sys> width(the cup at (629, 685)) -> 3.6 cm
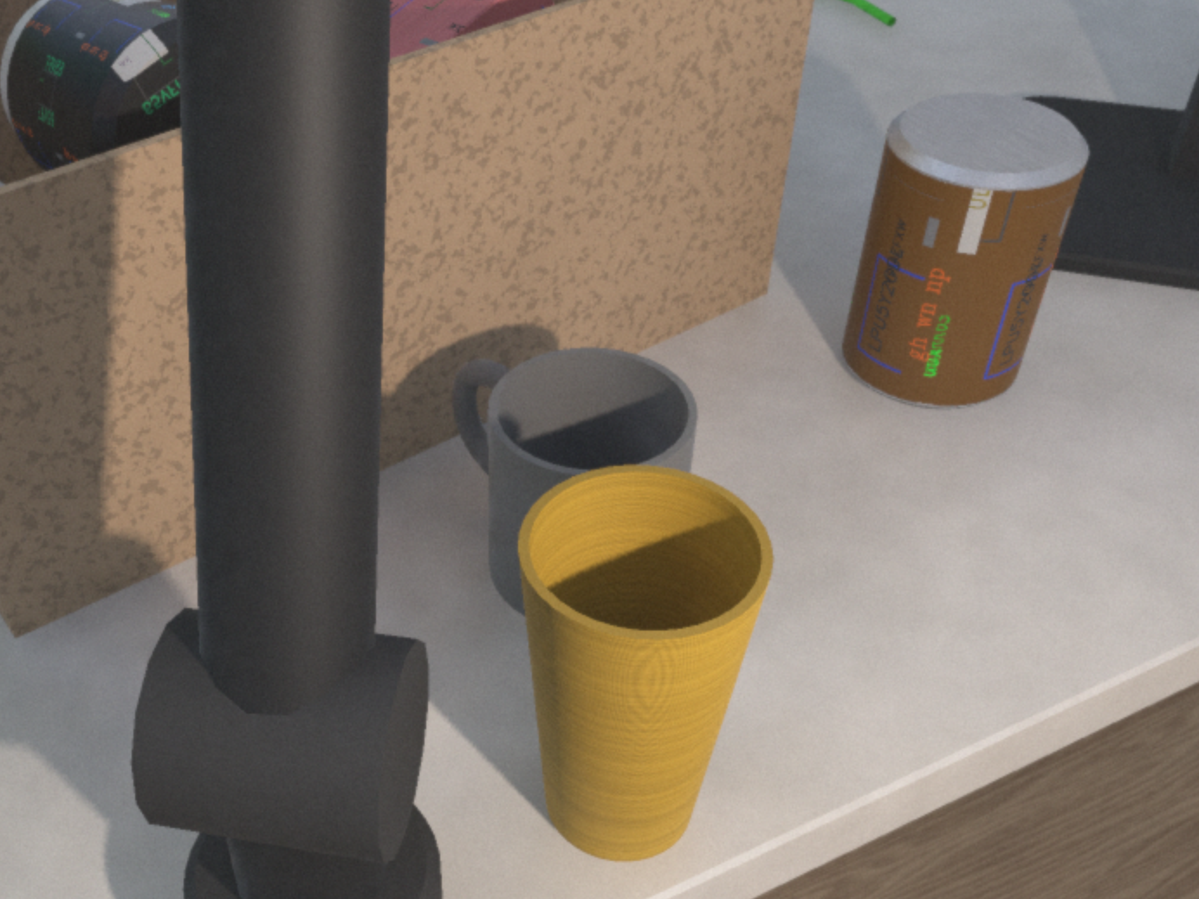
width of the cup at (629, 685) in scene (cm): 3.6
